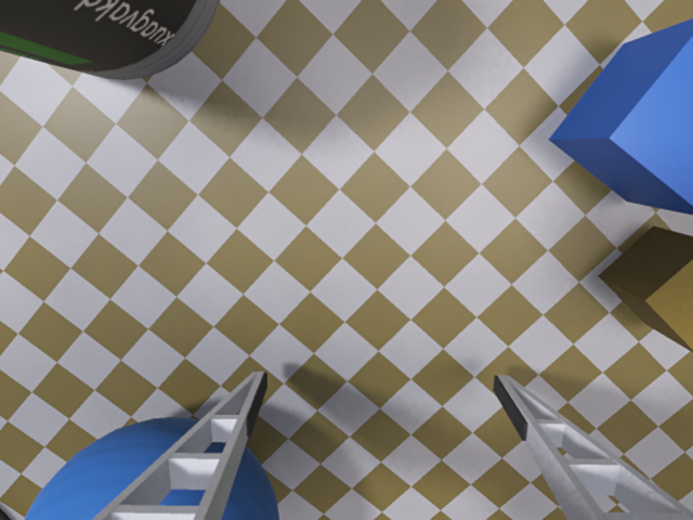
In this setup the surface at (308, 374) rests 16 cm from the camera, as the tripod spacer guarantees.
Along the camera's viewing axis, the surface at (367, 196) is 14 cm out.
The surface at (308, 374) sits 16 cm from the camera.
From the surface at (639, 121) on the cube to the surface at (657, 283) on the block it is 5 cm.
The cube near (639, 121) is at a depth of 11 cm.
